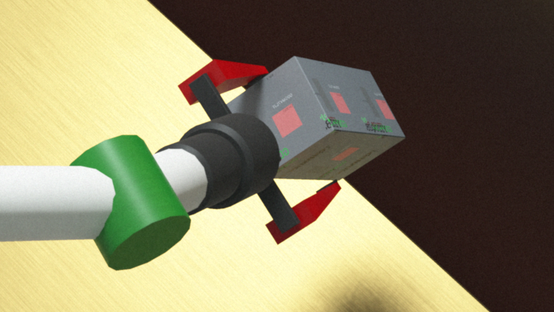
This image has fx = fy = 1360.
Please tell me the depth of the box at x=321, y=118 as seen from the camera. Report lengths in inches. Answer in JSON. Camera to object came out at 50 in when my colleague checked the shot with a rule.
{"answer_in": 50}
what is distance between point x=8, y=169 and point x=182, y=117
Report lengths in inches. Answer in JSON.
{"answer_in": 31.7}
